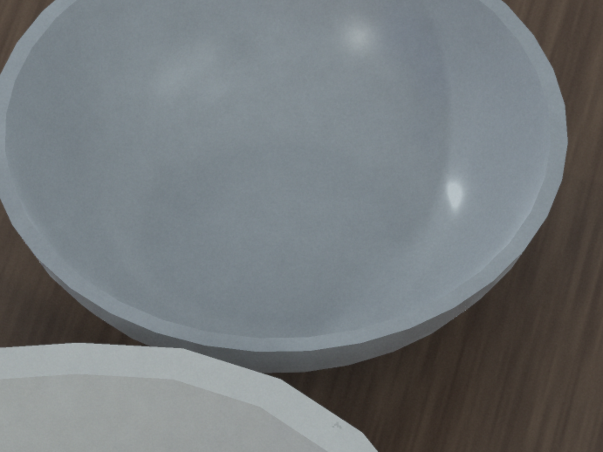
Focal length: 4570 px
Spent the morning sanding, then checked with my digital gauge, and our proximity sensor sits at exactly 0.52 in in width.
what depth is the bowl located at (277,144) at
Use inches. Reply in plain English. Around 32.9 in.
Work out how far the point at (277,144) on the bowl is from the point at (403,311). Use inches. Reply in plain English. Estimated: 1.9 in.
